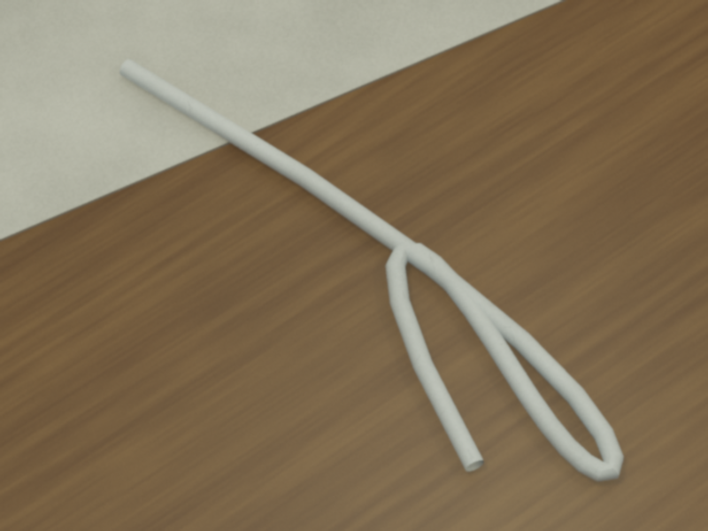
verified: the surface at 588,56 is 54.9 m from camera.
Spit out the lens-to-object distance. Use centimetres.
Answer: 54.9 m can't be right. It looks like about 54.9cm.
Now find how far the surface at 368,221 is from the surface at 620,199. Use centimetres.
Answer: about 6.5cm
